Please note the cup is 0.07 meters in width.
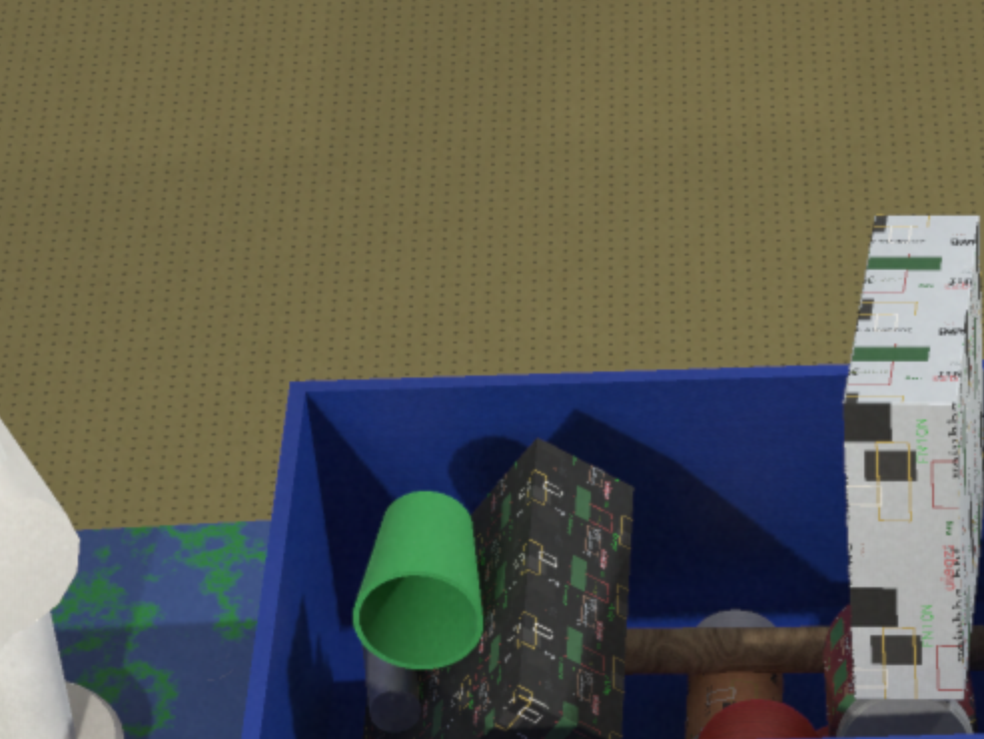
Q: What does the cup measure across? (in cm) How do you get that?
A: True span = 7.0 cm (your figure)
There's nothing to calculate: the width is 7.0 cm.
